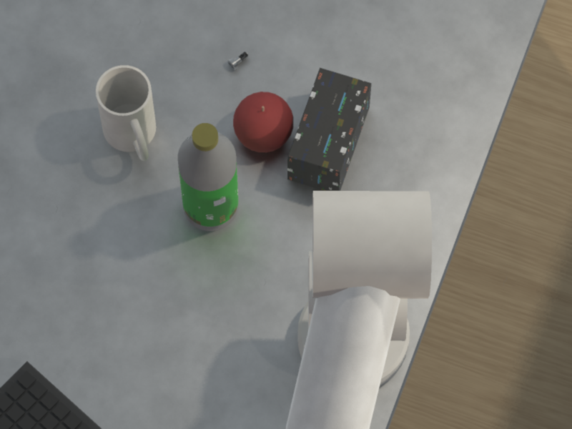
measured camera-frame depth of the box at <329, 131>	273 cm.
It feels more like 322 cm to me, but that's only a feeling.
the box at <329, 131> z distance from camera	273 cm.
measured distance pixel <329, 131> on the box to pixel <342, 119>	2 cm.
